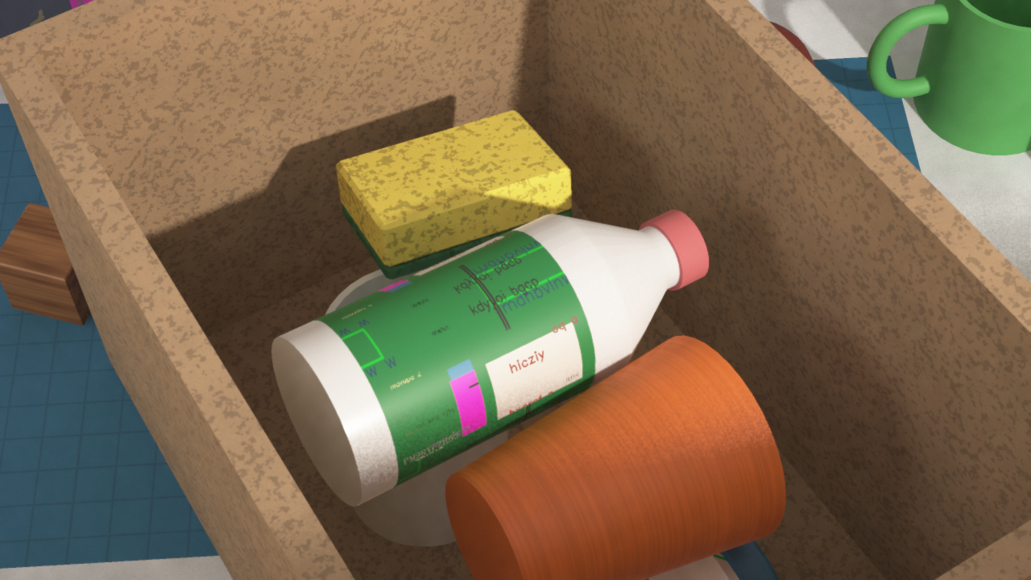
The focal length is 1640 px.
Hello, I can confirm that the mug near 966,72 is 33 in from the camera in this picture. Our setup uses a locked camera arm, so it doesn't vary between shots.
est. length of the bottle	6.9 in
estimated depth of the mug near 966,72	33 in
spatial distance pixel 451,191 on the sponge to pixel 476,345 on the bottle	4.6 in
